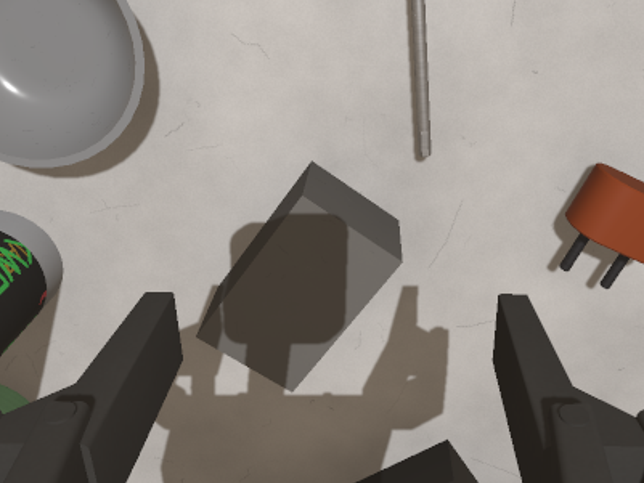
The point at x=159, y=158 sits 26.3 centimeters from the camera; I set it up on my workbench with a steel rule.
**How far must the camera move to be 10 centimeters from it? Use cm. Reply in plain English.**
That comes to 16.3 centimeters.

